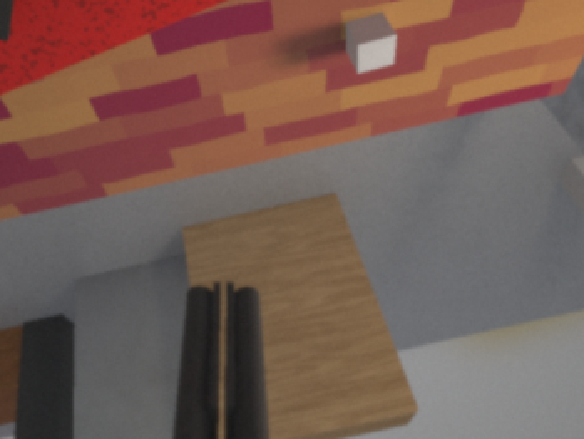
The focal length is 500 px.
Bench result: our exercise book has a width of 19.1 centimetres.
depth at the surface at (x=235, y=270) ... 210.2 centimetres
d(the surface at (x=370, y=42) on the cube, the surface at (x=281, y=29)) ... 7.1 centimetres
